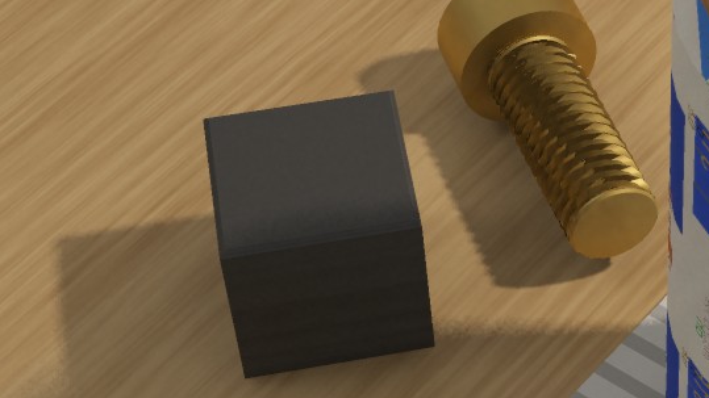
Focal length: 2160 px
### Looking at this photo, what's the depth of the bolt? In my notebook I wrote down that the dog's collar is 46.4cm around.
approximately 44.3cm

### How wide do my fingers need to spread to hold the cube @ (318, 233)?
approximately 3.7cm

